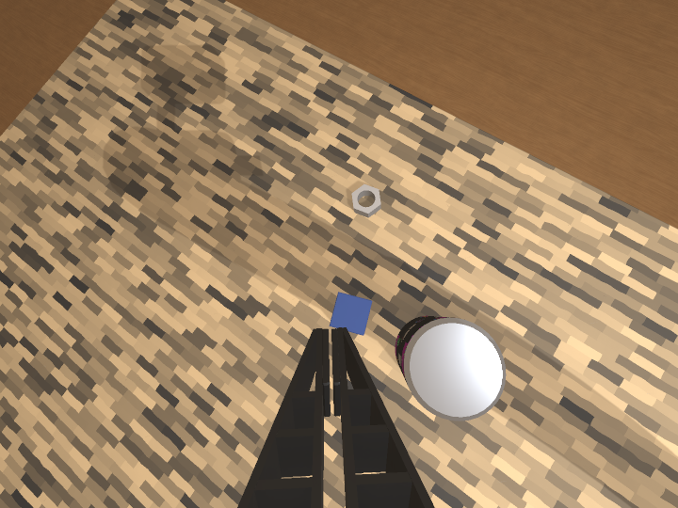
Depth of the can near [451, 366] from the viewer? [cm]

I'd say 22 cm.

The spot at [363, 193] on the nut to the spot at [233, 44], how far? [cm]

Looks like 30 cm.

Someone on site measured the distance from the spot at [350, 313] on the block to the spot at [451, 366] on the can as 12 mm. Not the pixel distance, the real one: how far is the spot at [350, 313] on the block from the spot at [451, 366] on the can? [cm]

That 12 mm doesn't fit this picture. I'd estimate 12 cm.

